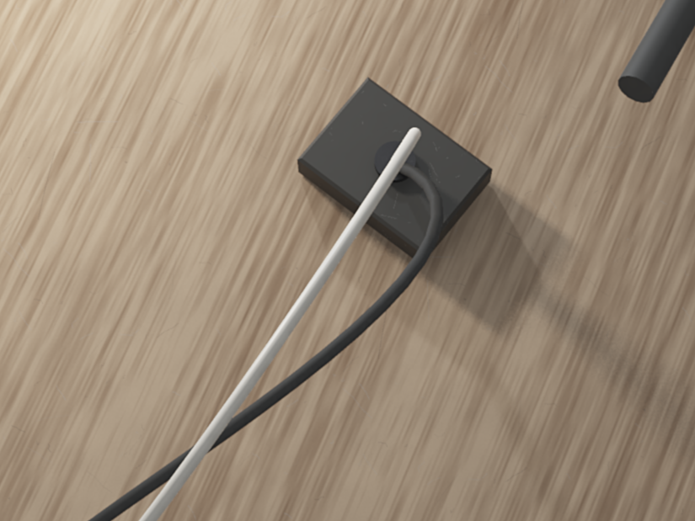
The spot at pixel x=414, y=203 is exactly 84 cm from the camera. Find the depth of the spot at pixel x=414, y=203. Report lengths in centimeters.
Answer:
84 centimeters
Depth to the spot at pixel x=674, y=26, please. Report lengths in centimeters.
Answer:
77.5 centimeters
